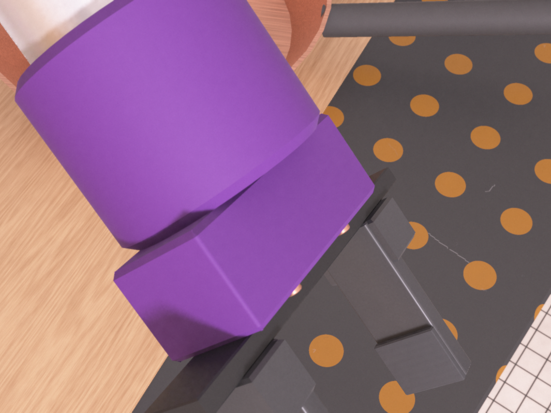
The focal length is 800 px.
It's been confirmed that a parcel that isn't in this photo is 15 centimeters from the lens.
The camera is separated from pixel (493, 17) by 49.7 centimeters.
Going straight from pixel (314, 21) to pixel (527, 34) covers 13.7 centimeters.
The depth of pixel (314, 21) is 53.5 centimeters.
